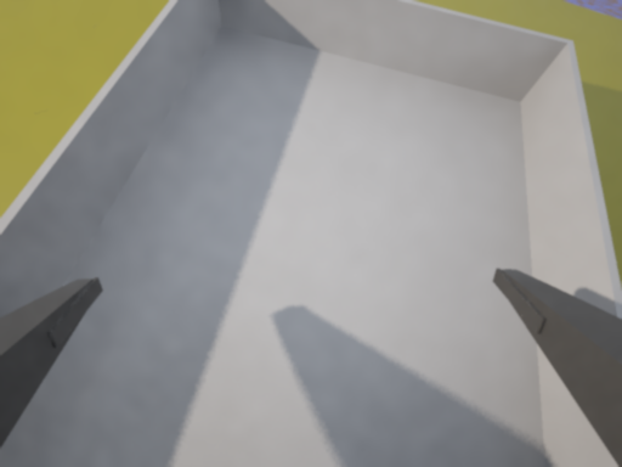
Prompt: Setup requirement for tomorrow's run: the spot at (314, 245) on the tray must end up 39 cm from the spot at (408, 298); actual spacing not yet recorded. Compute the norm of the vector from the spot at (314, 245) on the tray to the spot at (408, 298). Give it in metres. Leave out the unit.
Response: 0.042

